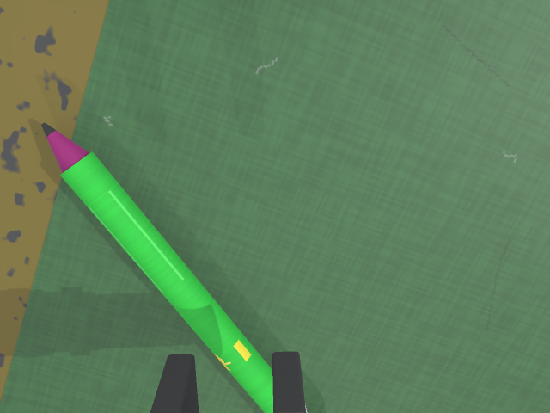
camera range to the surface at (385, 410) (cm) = 19
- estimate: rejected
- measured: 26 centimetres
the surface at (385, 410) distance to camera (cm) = 26
